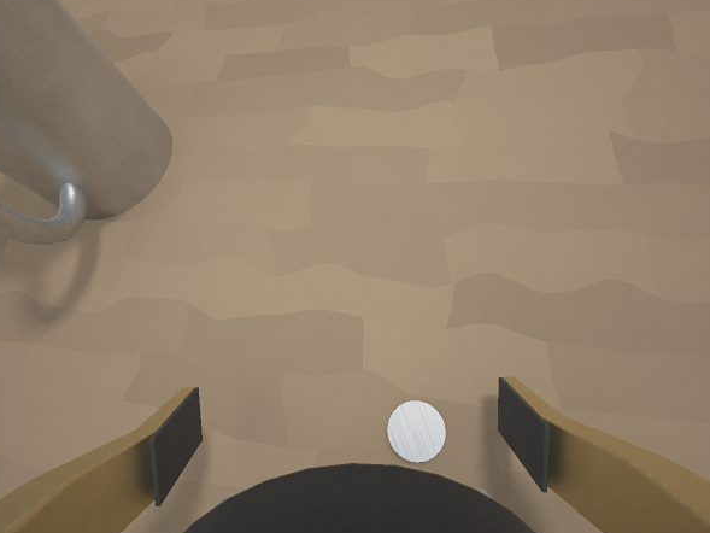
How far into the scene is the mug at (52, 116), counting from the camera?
about 15.6 centimeters
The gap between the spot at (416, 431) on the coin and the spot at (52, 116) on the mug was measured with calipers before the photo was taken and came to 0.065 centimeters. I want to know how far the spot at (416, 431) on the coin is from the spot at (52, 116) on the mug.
That 0.065 centimeters doesn't fit this picture. I'd estimate 17.7 centimeters.
